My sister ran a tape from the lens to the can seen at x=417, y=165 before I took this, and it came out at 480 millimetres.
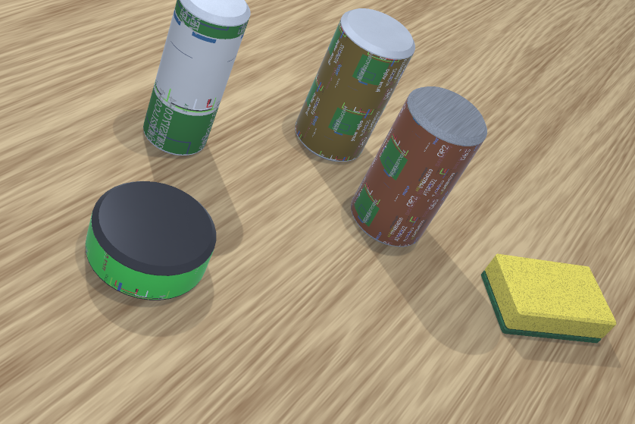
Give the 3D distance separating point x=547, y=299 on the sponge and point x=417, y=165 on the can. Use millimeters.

125

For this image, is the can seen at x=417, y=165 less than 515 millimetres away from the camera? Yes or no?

Yes.

